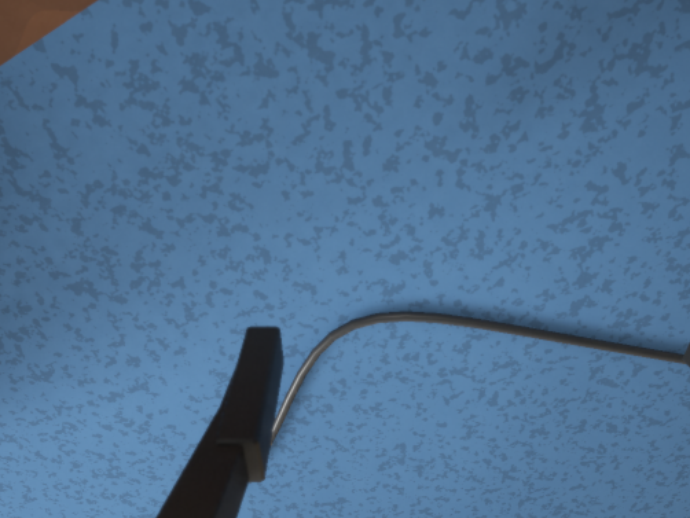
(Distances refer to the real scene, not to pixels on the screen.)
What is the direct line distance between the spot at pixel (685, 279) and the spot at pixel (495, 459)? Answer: 0.107 m
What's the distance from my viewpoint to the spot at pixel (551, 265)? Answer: 0.158 m
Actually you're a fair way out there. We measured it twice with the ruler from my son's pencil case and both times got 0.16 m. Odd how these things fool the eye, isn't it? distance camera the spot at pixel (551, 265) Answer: 0.16 m
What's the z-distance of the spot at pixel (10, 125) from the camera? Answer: 0.133 m
